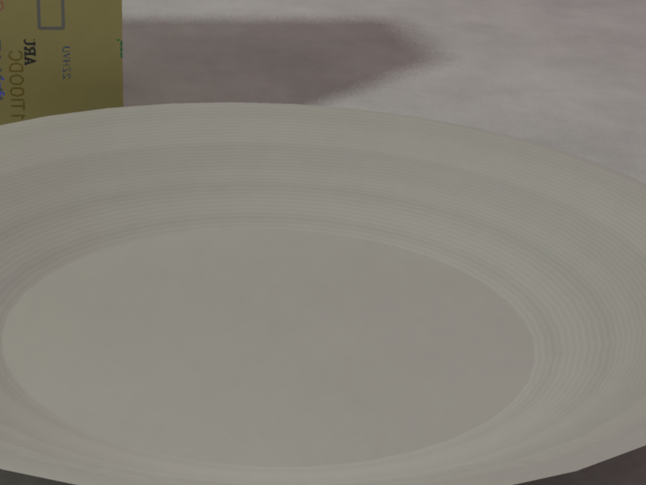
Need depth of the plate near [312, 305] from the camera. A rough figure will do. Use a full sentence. The distance from the camera to the plate near [312, 305] is 0.28 meters.
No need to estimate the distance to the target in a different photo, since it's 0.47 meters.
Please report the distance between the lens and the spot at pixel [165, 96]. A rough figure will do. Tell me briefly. The spot at pixel [165, 96] sits 0.43 meters from the camera.
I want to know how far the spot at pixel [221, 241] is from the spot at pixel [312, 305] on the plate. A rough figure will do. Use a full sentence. The spot at pixel [312, 305] on the plate and the spot at pixel [221, 241] are 0.04 meters apart.
